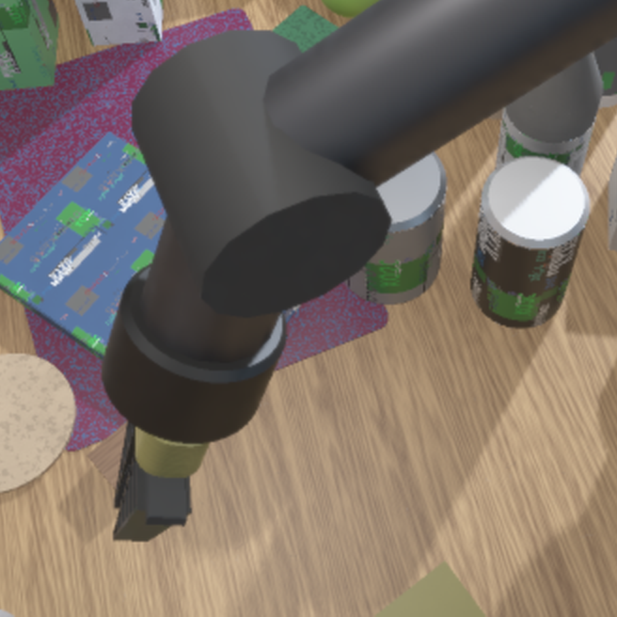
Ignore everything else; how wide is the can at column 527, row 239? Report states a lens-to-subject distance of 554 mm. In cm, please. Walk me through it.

Depth = 55.4 cm (your figure)
Edges: (478, 230), (576, 255)
Size in pixels = √((576 - 478)² + (255 - 230)²) = 101 px
Focal length ≈ 1050 px
Physical size = depth × size in pixels / focal length = 55.4 × 101 / 1050 = 5.3 cm
